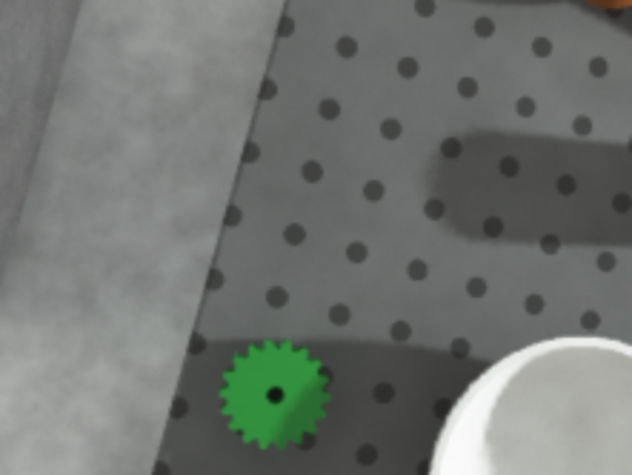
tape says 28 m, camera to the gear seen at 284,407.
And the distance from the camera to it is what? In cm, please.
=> Roughly 27.9 cm. The 28 m figure must have the wrong number or unit.
